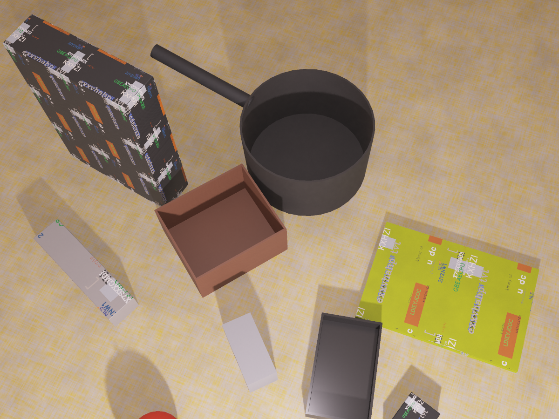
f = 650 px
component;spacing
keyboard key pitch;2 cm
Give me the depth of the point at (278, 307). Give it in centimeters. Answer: 95.7
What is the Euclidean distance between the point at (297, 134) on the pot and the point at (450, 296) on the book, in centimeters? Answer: 35.9
